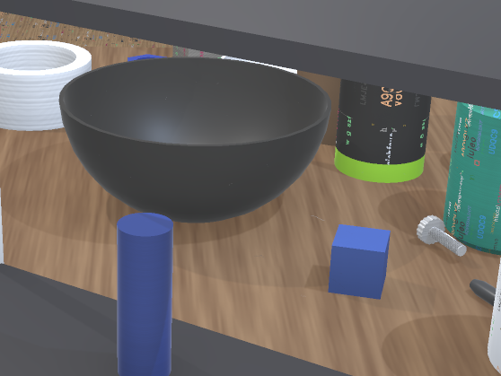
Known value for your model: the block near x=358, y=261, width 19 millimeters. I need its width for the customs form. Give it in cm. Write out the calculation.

Actual span = 1.9 cm, as given
So the width is 1.9 cm.
